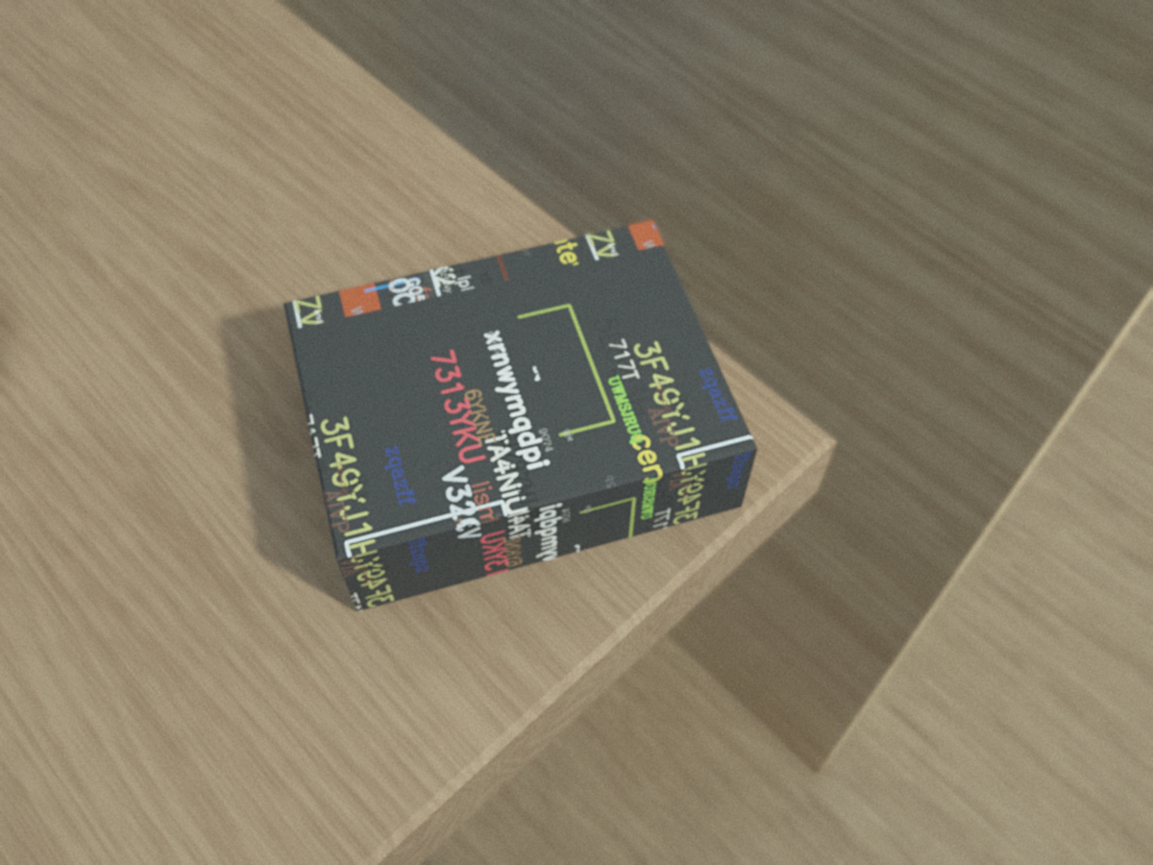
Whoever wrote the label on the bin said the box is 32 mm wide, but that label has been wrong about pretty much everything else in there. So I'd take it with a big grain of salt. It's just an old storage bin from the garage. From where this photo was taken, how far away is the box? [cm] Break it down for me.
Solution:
True size ≈ 9.4 cm
Endpoints: (315, 458), (712, 352)
Size in pixels = √((712 - 315)² + (458 - 352)²) = 411 px
Focal length ≈ 1100 px
Depth = focal length · true size / size in pixels = 1100 · 9.4 / 411 = 25.2 cm
